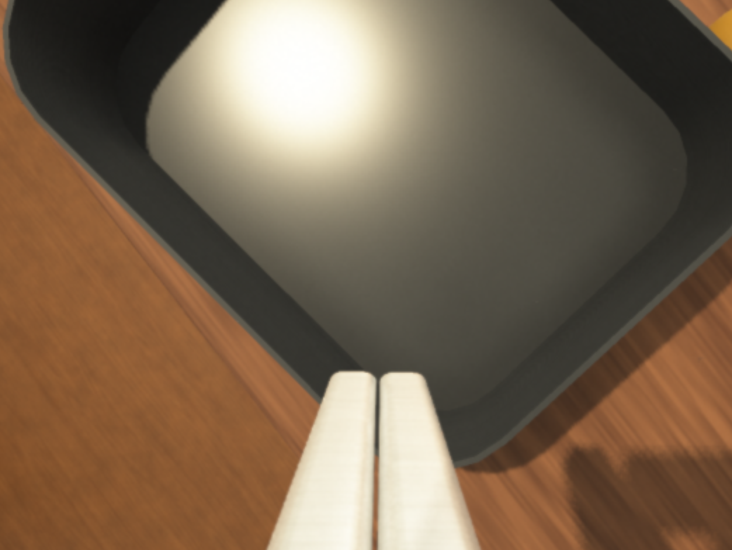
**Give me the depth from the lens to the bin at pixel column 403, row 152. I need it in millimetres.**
327 millimetres.

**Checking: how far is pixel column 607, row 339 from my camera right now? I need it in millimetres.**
239 millimetres.

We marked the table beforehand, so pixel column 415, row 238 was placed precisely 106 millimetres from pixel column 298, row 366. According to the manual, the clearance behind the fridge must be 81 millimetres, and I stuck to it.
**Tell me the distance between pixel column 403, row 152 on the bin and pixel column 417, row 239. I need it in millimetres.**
49 millimetres.

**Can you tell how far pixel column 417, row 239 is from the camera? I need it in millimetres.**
330 millimetres.

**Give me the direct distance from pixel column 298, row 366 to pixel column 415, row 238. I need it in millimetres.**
106 millimetres.

